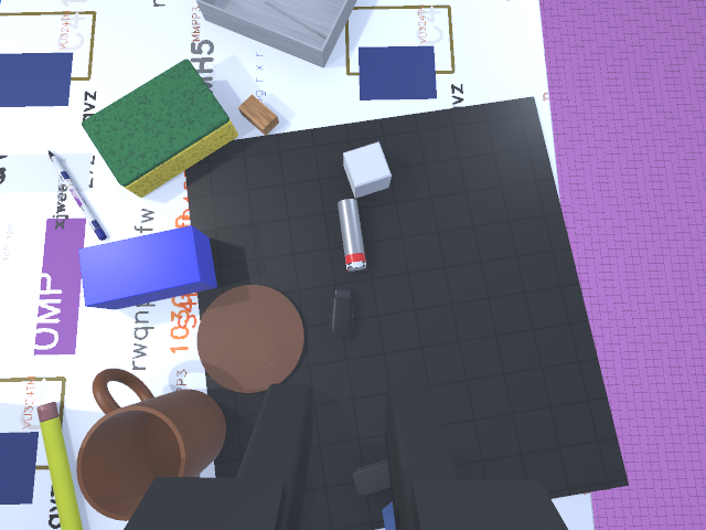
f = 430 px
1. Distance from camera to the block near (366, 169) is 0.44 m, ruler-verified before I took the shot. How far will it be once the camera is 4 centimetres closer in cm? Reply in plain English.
That would be 40 centimetres.
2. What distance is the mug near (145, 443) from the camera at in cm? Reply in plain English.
The mug near (145, 443) is at a depth of 42.7 centimetres.
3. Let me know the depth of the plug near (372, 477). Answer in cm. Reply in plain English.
The plug near (372, 477) is at a depth of 42 centimetres.
